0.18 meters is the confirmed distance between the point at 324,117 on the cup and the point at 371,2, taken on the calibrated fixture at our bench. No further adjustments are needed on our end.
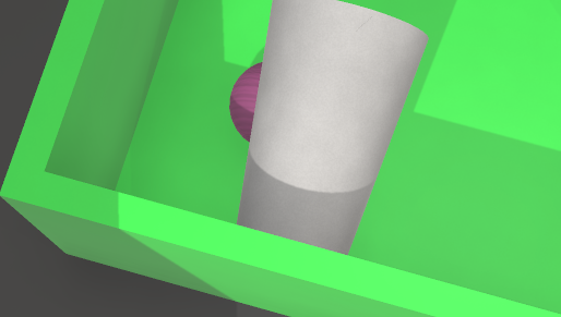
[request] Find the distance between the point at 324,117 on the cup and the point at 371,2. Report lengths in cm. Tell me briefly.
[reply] According to the information above, 18 cm.
